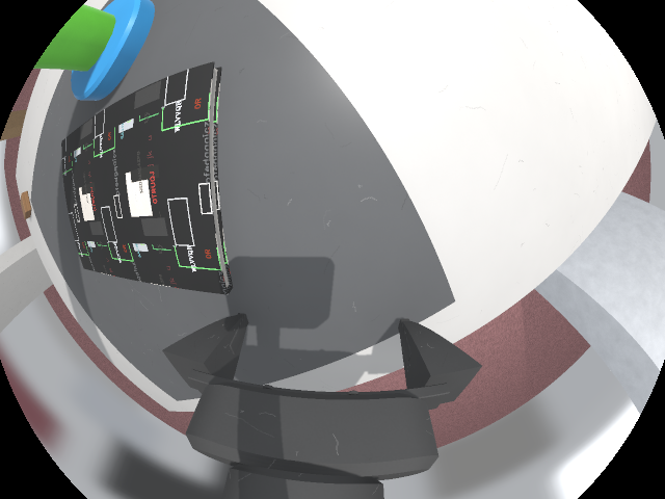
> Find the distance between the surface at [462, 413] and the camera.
159.8cm
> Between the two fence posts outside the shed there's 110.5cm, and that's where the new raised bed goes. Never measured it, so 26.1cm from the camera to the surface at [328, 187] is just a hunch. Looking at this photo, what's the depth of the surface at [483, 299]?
13.3cm
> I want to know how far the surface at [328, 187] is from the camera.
10.2cm
